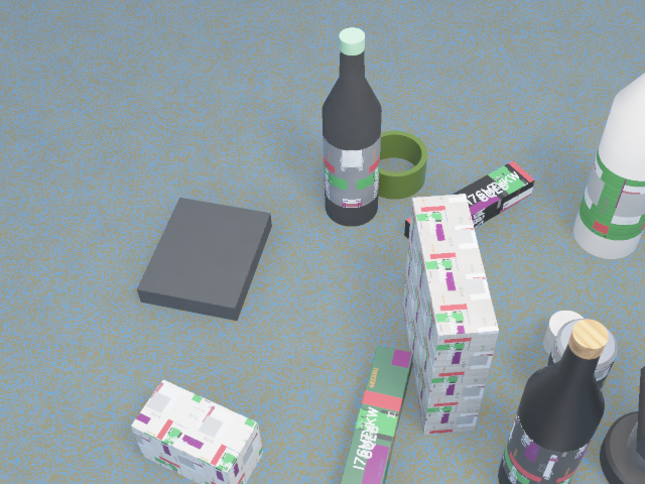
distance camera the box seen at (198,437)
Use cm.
Looks like 92.3 cm.
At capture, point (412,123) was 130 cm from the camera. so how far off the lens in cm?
It's 130 cm.
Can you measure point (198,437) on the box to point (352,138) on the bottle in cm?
Straight line: 39.9 cm.
